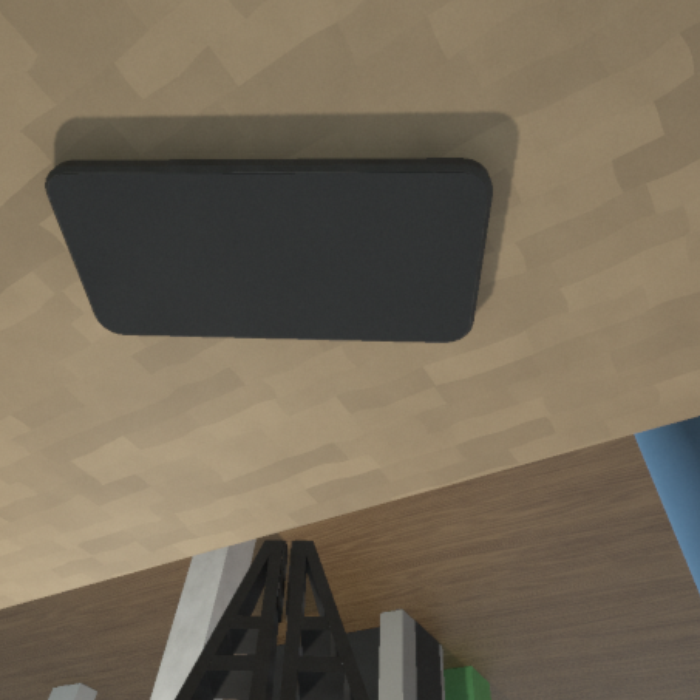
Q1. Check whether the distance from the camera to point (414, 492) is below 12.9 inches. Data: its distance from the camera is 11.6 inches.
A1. Yes.

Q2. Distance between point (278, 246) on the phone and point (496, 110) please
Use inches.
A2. 3.2 inches.

